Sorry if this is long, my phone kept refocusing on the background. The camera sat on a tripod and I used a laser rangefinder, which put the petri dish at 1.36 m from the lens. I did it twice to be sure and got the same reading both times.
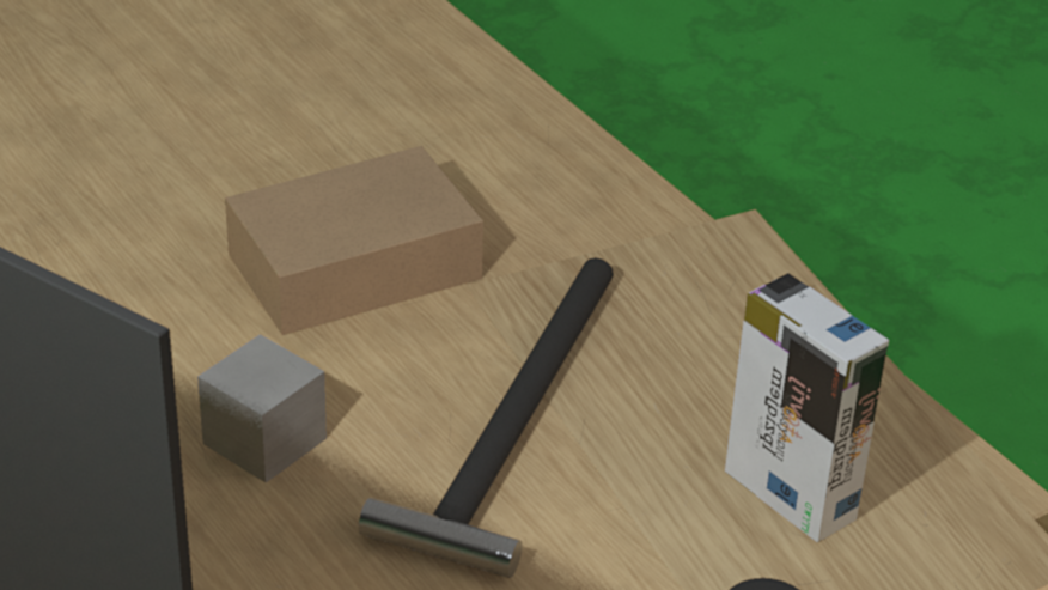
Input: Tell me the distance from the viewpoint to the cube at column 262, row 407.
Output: around 1.63 m
